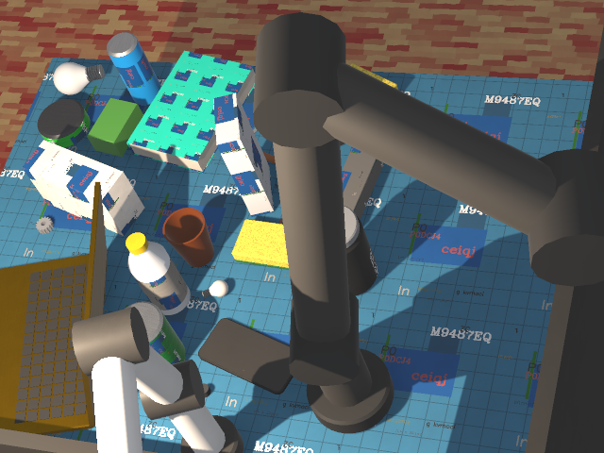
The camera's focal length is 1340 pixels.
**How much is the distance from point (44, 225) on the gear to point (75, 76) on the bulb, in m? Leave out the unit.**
0.28

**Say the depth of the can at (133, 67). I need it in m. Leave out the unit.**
2.19

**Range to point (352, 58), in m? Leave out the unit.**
3.37

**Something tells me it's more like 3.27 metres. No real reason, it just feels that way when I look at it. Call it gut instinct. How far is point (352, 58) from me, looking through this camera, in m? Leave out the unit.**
3.37

